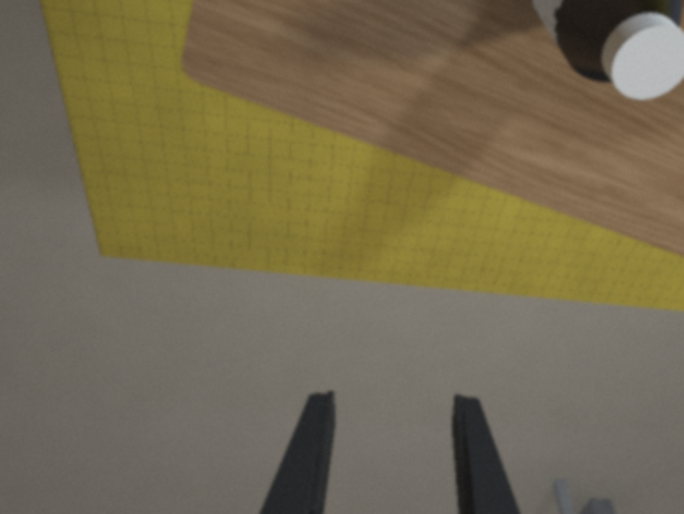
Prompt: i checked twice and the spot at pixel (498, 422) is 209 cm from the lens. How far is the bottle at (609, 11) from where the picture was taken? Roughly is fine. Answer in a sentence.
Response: The camera depth at the bottle at (609, 11) is 24 cm.

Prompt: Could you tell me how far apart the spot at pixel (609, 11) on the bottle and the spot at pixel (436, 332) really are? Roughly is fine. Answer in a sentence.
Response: From the spot at pixel (609, 11) on the bottle to the spot at pixel (436, 332) it is 157 cm.

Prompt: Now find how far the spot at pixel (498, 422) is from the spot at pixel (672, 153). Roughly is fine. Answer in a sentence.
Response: The 3D distance between the spot at pixel (672, 153) and the spot at pixel (498, 422) comes to 183 cm.

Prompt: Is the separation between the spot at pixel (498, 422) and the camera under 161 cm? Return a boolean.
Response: False

